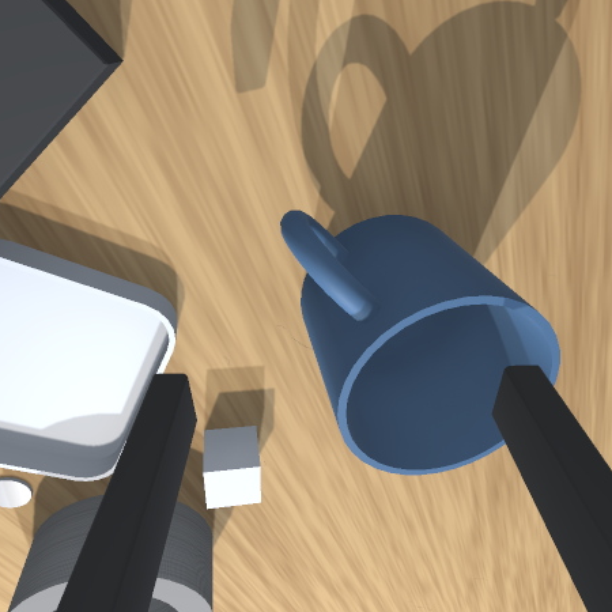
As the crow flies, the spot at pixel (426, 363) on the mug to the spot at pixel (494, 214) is 79 millimetres.
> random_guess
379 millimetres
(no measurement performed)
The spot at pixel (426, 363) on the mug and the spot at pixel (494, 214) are 79 millimetres apart.
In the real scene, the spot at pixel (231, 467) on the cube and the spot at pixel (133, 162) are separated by 151 millimetres, point to point.
